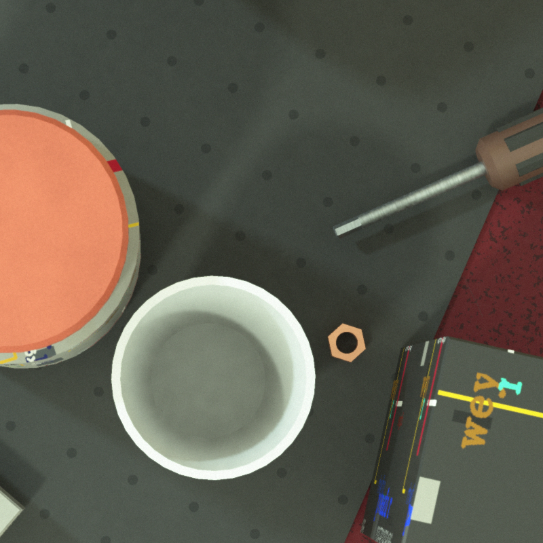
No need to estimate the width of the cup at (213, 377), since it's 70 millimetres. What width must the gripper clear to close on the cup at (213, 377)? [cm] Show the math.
Real size = 7.0 cm (given)
So the width is 7.0 cm.
